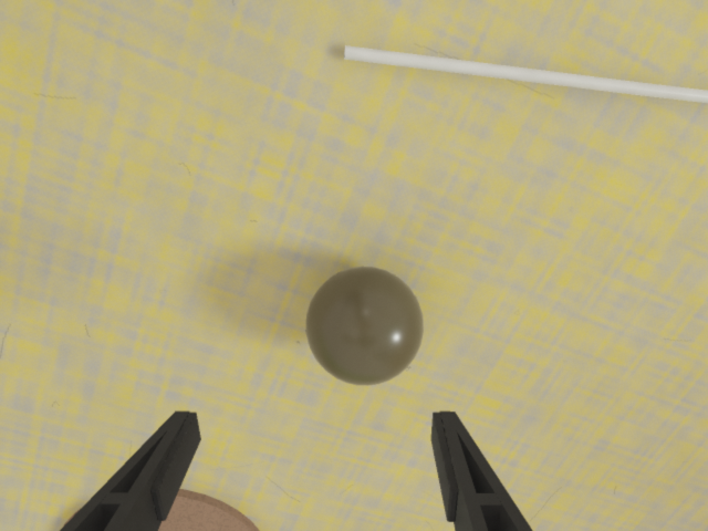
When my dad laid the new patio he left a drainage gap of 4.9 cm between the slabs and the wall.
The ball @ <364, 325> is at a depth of 13.4 cm.
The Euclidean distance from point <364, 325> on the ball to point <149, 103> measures 9.7 cm.
